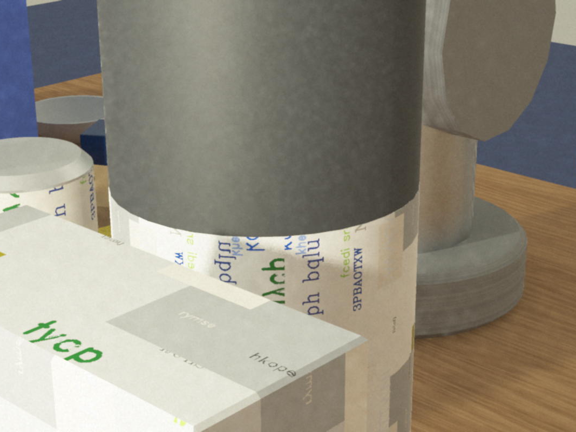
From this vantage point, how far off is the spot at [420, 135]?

318 mm

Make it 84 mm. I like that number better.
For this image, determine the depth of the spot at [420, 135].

318 mm

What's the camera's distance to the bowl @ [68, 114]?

917 mm

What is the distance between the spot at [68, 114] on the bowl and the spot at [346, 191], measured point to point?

654 mm

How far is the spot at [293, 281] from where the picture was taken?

298 mm

